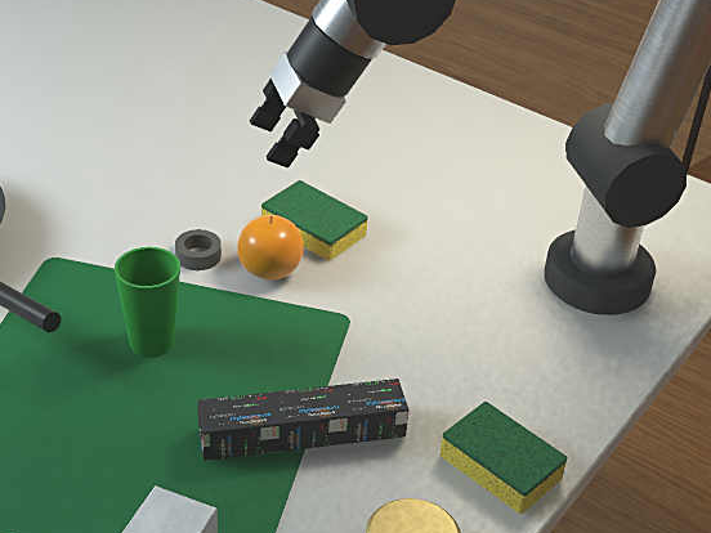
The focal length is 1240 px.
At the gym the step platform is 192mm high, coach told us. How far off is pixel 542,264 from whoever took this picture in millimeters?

1448

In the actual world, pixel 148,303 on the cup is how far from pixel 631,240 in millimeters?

523

